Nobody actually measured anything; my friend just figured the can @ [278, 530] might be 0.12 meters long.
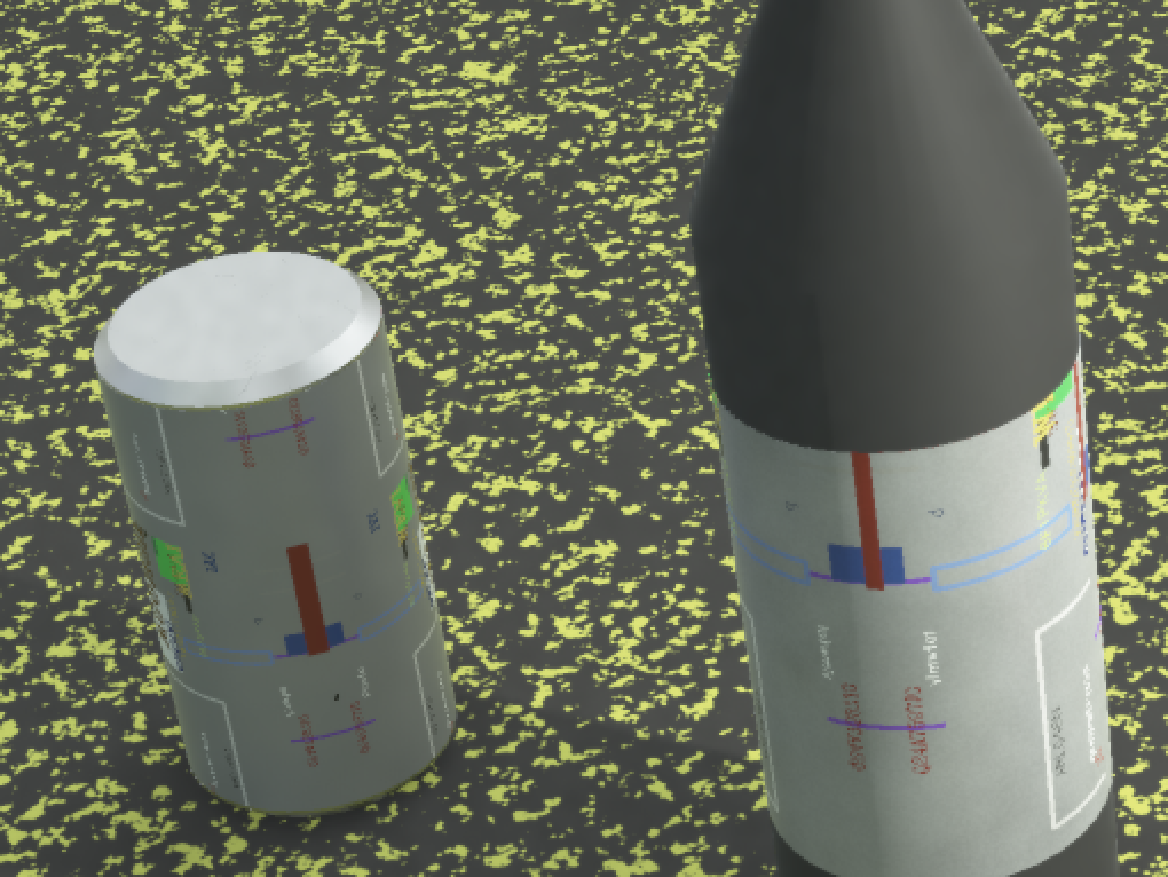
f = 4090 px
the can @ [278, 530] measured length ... 0.133 meters
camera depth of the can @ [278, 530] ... 0.924 meters
